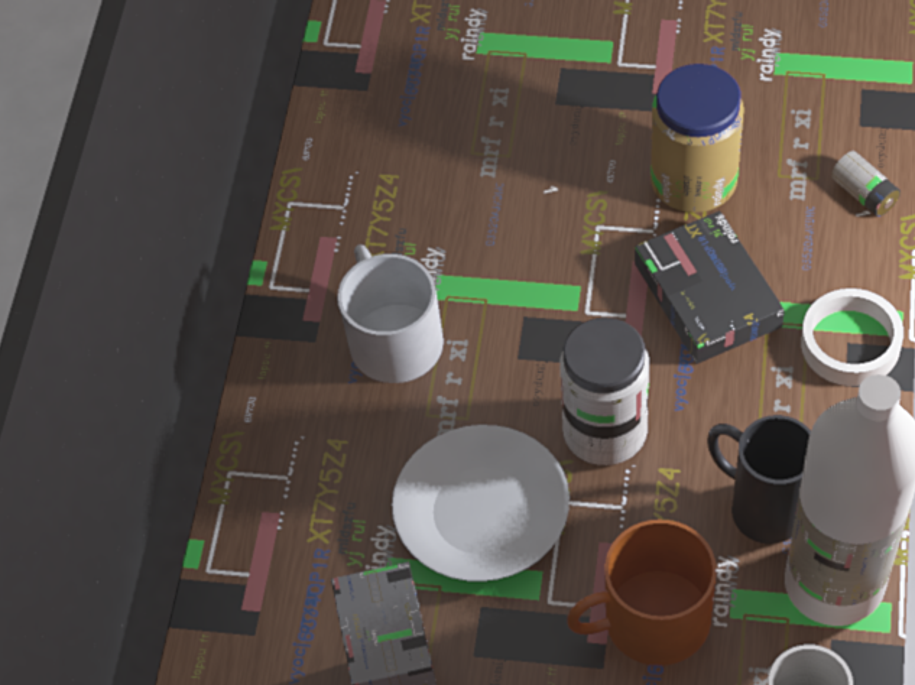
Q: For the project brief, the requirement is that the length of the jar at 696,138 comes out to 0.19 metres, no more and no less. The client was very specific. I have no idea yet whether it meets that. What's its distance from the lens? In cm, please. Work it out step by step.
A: Physical span ~ 14.0 cm
Edges: (694, 211), (699, 64)
Apparent span = sqrt((699 - 694)**2 + (211 - 64)**2) = 147 px
Focal length ~ 1860 px
Depth = focal length * physical span / apparent span = 1860 * 14.0 / 147 = 177.1 cm
